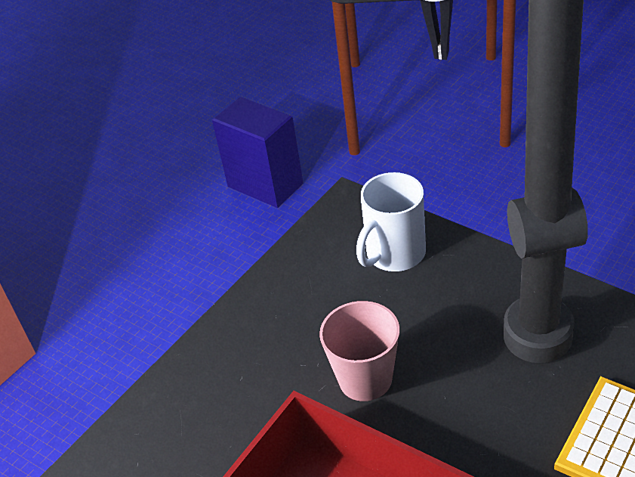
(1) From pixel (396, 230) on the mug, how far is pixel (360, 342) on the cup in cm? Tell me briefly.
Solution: About 15.1 centimeters.
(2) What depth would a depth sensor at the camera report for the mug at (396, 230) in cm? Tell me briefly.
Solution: Approximately 119.4 centimeters.
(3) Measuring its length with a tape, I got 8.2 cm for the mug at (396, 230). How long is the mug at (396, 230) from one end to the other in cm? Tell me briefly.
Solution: 8.2 centimeters end to end.
